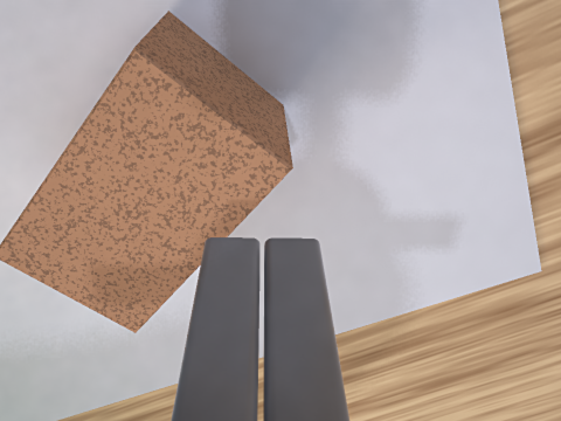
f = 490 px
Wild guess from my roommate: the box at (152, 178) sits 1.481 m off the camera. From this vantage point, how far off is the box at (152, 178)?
roughly 0.151 m

